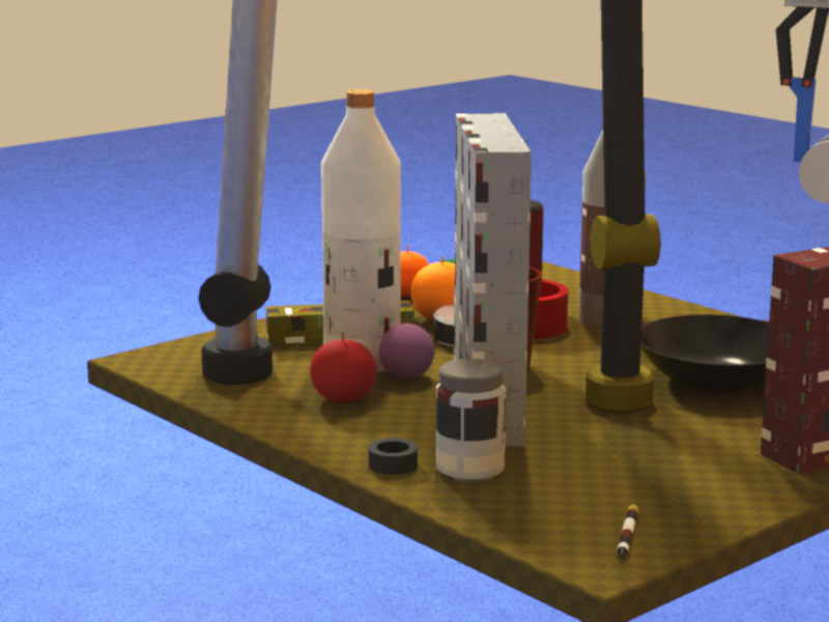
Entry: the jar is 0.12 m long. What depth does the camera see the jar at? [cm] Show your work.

True span = 12.0 cm (given)
Endpoints: (470, 359), (470, 481)
Apparent span = 481 − 359 = 122 px
Focal length ≈ 1670 px
Depth = focal length × true span / apparent span = 1670 × 12.0 / 122 = 164.3 cm
